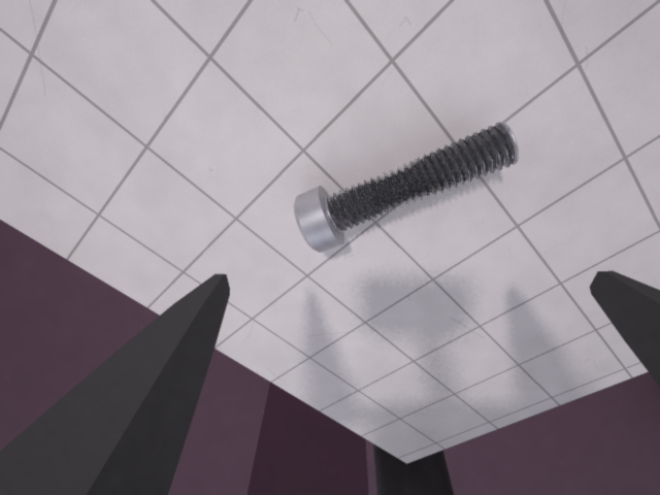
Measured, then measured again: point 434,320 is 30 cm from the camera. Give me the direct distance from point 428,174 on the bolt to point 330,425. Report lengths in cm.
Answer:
229.9
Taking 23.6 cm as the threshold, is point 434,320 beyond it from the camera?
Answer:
yes
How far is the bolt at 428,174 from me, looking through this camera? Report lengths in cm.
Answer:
19.6
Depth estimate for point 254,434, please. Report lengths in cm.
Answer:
277
